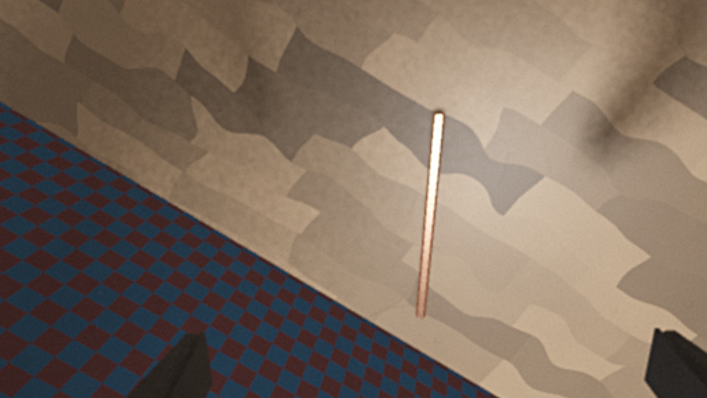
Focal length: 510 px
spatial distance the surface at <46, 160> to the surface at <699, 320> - 69.6 centimeters
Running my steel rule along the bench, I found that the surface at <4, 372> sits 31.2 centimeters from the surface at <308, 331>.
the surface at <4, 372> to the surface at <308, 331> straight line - 31.2 centimeters
